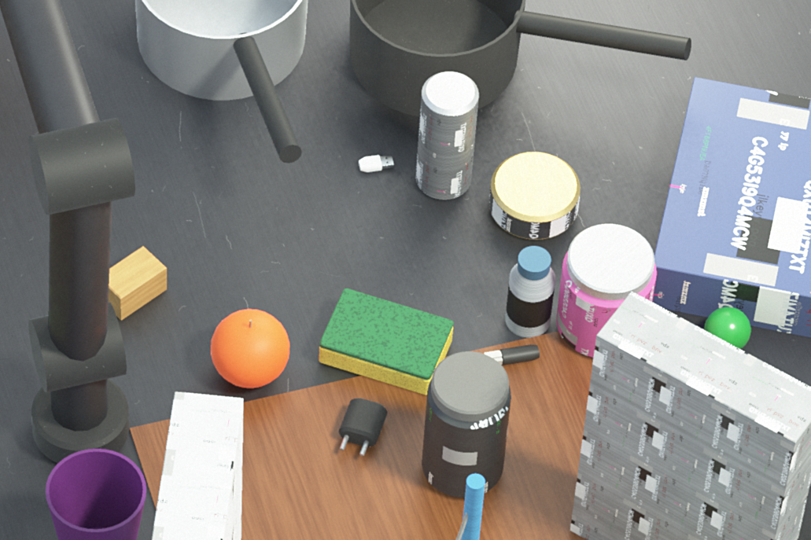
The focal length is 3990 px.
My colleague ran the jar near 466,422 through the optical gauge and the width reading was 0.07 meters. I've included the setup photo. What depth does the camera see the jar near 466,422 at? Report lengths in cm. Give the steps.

Physical size = 7.0 cm, as given
Edge pixels: (425, 420), (507, 428)
Size in pixels = sqrt((507 - 425)^2 + (428 - 420)^2) = 82 px
Depth = focal length * physical size / size in pixels = 3990 * 7.0 / 82 = 340.6 cm
